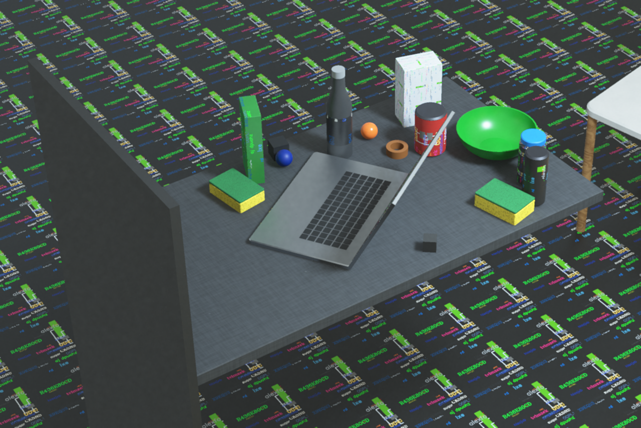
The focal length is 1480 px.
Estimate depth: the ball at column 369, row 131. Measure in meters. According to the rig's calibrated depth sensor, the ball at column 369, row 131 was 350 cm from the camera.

3.5 metres

